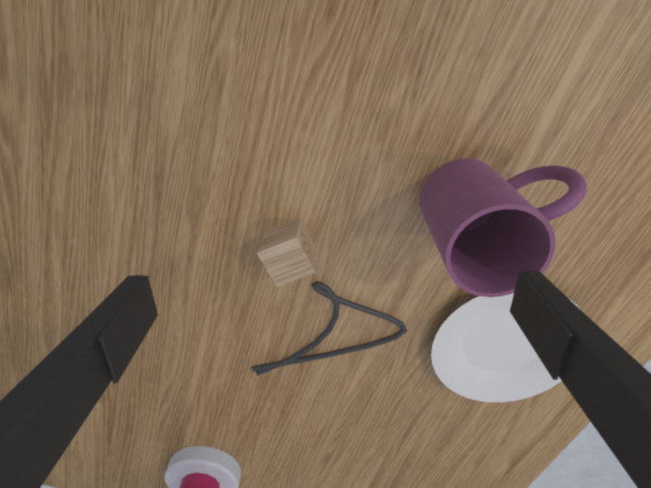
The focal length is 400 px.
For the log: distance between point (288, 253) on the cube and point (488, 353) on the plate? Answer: 23.2 cm
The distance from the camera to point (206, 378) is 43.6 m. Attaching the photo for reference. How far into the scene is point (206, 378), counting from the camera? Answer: That 43.6 m doesn't fit this picture. I'd estimate 43.6 cm.
